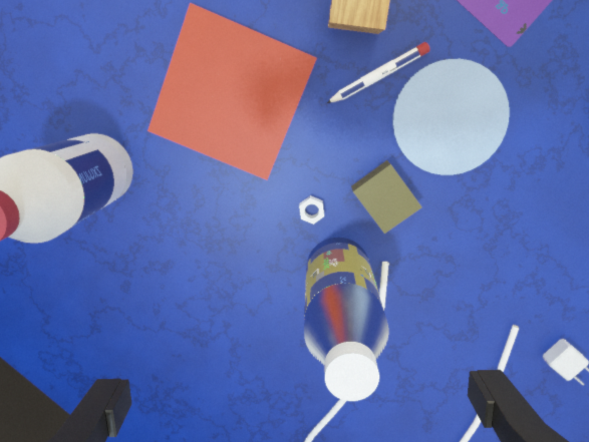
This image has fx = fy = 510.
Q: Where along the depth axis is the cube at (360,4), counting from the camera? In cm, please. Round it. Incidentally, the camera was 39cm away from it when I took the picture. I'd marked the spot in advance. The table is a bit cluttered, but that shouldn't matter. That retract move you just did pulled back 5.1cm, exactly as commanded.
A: 39
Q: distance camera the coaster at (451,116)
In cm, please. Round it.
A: 45
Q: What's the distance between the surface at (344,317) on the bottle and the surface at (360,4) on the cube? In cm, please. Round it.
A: 24
